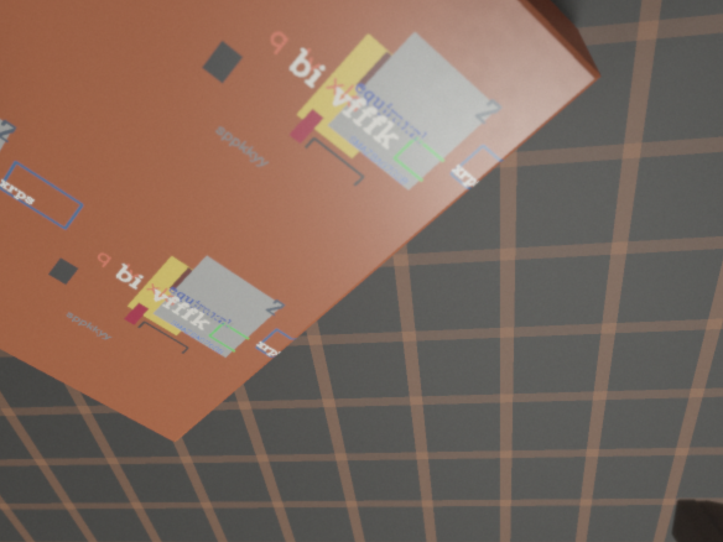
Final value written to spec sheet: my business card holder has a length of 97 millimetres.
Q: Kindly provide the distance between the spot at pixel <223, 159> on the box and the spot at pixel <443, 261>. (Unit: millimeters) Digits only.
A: 59
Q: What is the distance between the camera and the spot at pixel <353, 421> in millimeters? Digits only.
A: 193
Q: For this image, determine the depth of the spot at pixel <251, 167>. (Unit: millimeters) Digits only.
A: 119
